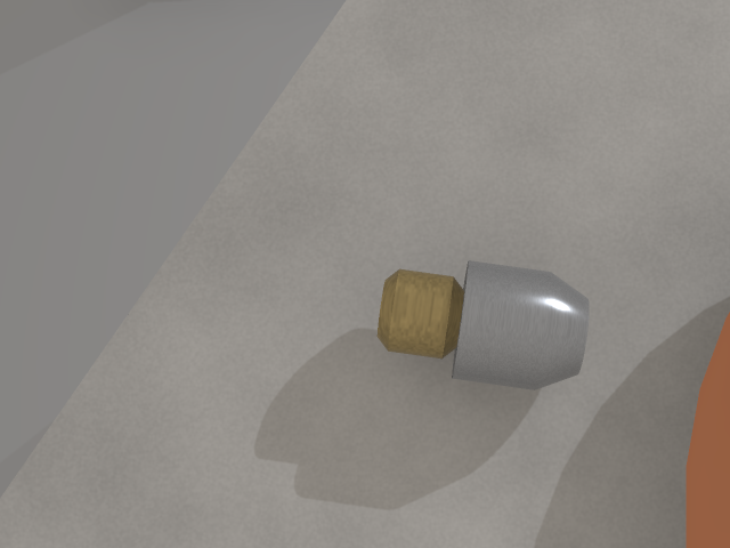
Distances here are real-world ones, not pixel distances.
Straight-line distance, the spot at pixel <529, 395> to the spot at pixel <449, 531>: 28 millimetres.
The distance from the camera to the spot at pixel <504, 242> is 227 millimetres.
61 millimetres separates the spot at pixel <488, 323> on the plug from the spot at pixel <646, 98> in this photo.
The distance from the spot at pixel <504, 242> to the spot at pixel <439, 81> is 34 millimetres.
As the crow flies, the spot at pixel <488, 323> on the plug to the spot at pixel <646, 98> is 61 millimetres.
